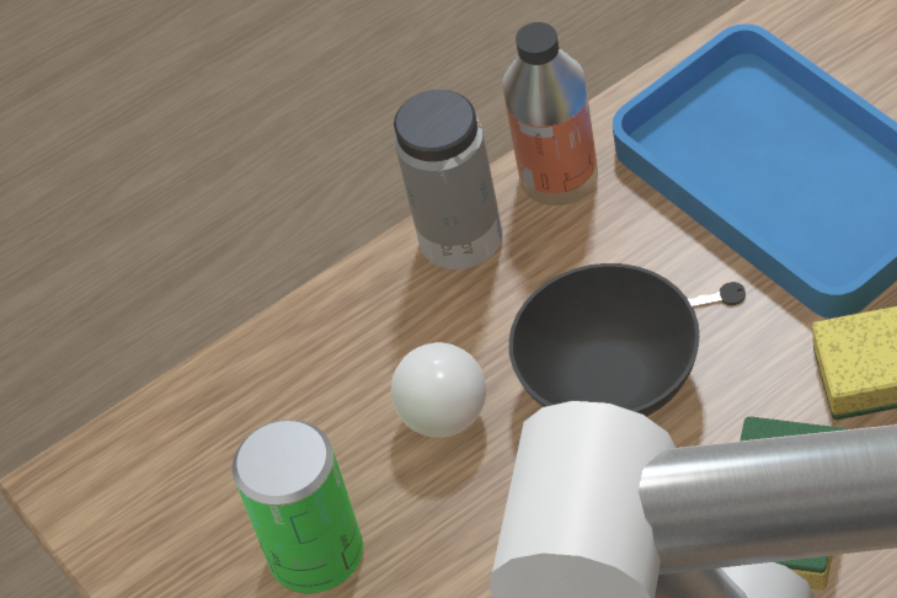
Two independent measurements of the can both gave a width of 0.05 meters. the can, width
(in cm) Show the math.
True span = 5.0 cm, as given
Answer: 5.0 cm
